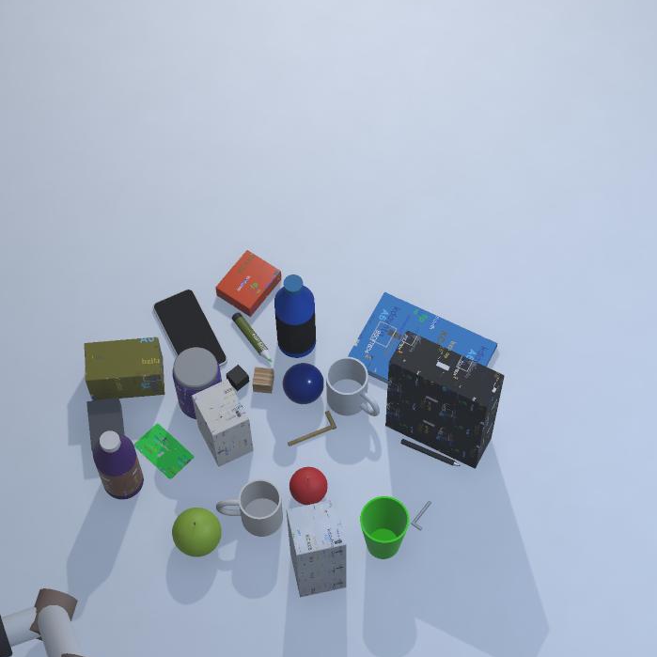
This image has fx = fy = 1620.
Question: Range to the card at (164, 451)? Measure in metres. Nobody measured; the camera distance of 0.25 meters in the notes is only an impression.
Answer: 2.59 meters.

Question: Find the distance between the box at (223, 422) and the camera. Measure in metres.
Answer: 2.47 meters.

